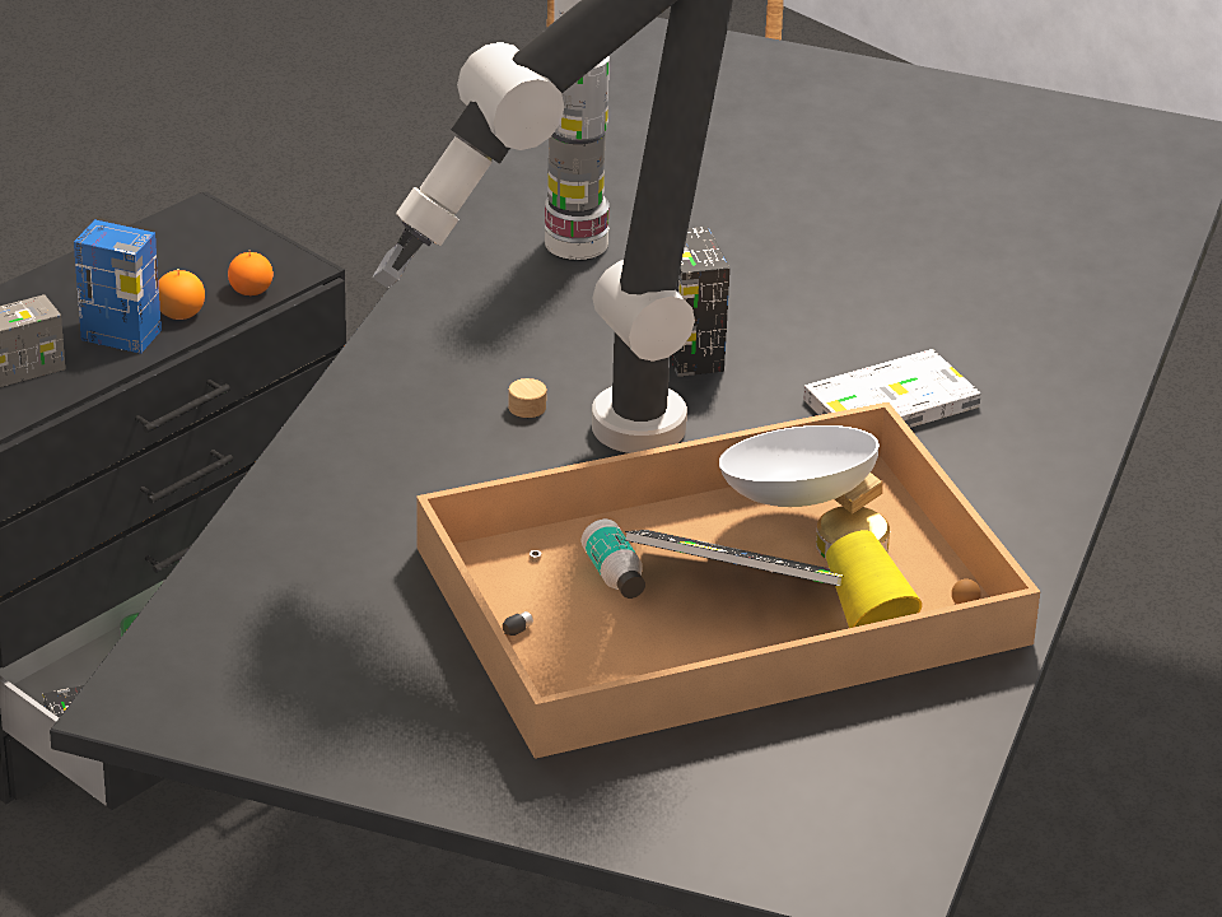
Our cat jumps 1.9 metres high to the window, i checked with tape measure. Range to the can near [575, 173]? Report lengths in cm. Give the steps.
Physical span ≈ 7.2 cm
Edge pixels: (549, 170), (604, 172)
Apparent span = √((604 - 549)² + (172 - 170)²) = 55 px
Focal length ≈ 3290 px
Depth = focal length × physical span / apparent span = 3290 × 7.2 / 55 = 430.7 cm
